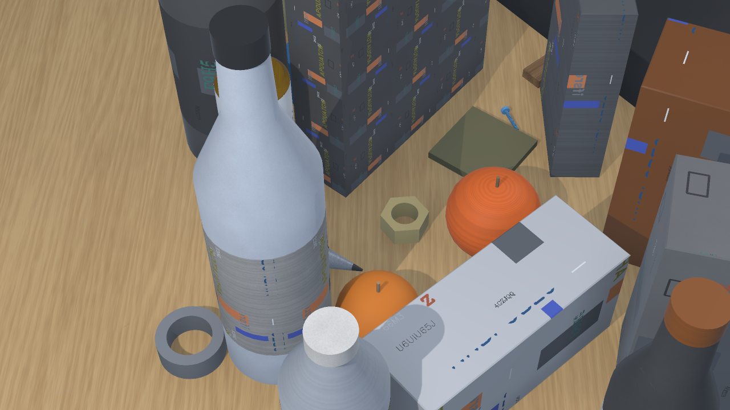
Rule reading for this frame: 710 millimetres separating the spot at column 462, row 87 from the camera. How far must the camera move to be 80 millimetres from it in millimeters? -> 630 millimetres
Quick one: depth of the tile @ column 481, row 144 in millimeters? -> 674 millimetres
